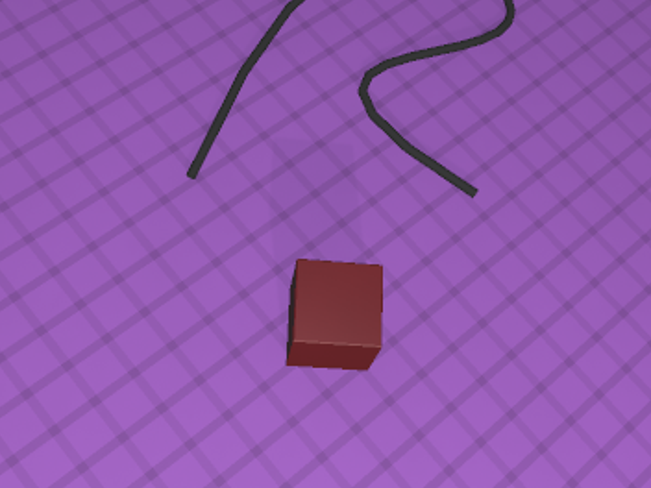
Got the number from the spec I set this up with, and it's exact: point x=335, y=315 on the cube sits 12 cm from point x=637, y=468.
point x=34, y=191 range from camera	30.4 cm.
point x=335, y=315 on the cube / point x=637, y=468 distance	12 cm.
